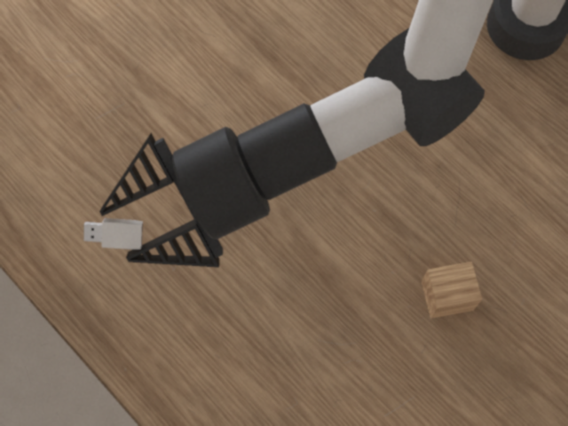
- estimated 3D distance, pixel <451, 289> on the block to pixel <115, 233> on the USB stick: 252 mm.
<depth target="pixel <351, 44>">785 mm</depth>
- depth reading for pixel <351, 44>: 785 mm.
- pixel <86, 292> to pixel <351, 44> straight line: 308 mm.
